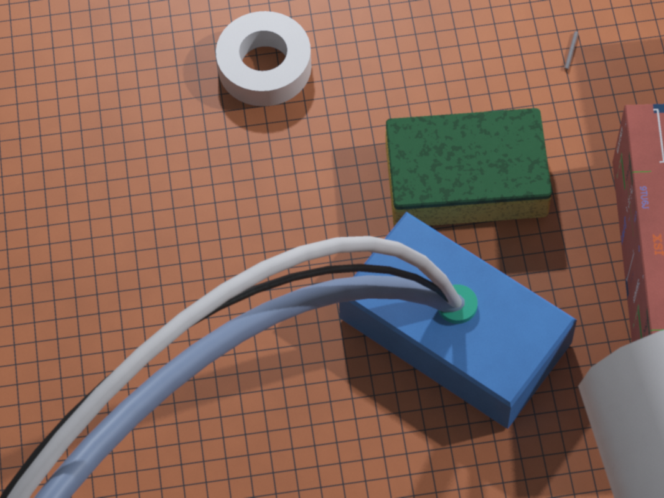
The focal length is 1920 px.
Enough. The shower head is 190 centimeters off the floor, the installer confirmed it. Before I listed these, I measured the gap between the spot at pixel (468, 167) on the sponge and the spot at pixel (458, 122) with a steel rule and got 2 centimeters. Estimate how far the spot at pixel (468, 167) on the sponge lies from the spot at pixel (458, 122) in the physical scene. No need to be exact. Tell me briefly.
Straight line: 2 centimeters.
